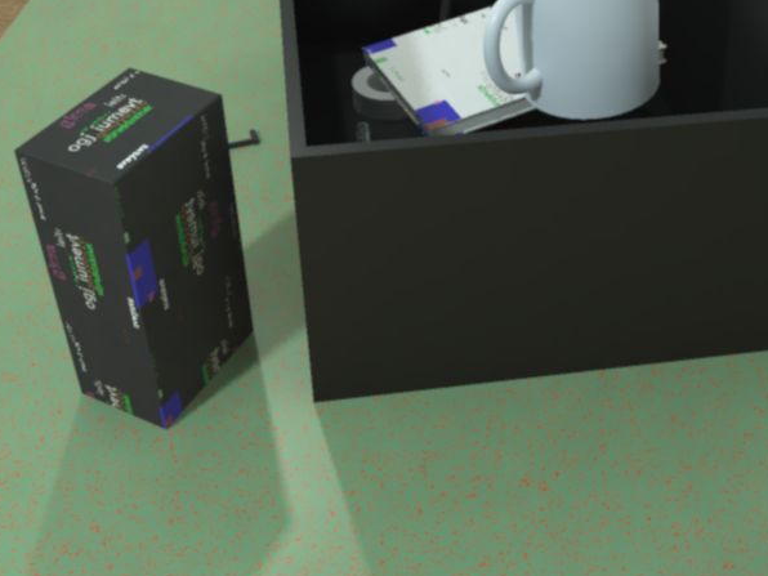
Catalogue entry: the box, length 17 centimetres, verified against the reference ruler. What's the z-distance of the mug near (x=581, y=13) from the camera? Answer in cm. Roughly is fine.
57 centimetres

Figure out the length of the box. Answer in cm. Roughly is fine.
17 centimetres

